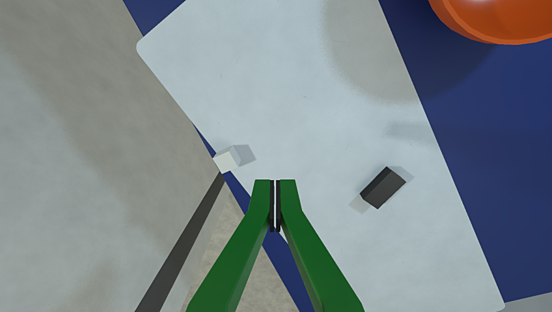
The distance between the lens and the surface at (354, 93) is 0.222 meters.
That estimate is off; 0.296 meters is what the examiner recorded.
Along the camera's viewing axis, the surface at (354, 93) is 0.296 meters out.
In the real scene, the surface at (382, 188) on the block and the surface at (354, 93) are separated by 0.141 meters, point to point.
